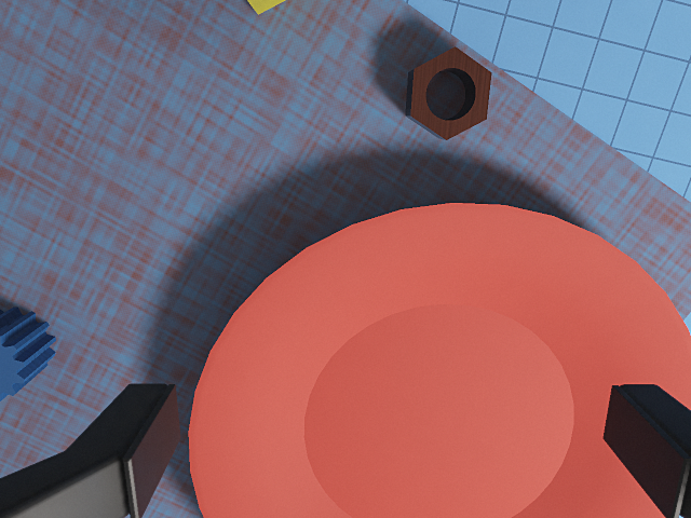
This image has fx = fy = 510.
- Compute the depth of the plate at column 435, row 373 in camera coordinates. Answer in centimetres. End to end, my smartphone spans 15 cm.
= 20.8
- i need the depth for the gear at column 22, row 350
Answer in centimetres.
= 18.8
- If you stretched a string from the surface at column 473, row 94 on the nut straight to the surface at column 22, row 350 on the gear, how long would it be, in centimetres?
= 18.5
